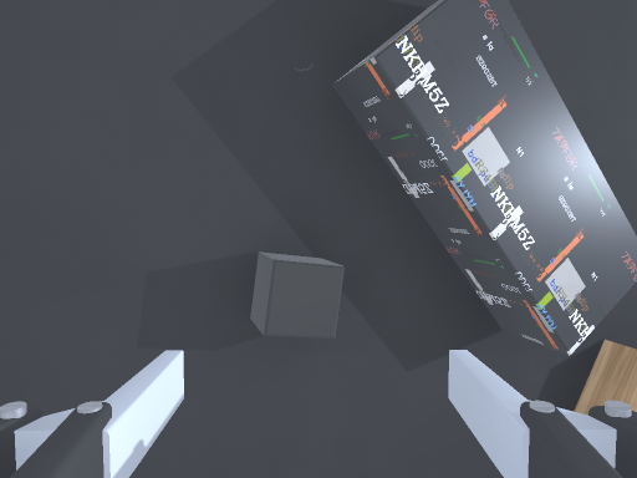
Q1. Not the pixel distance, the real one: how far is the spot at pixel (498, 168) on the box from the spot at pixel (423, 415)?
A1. 13.6 cm

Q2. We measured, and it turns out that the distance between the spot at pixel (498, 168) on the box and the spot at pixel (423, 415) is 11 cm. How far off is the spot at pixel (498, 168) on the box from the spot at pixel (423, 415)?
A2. 11 cm

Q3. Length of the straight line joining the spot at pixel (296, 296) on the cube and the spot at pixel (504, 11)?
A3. 11.7 cm

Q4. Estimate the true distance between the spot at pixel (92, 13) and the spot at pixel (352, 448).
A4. 18.5 cm

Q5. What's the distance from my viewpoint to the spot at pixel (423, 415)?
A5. 20.3 cm

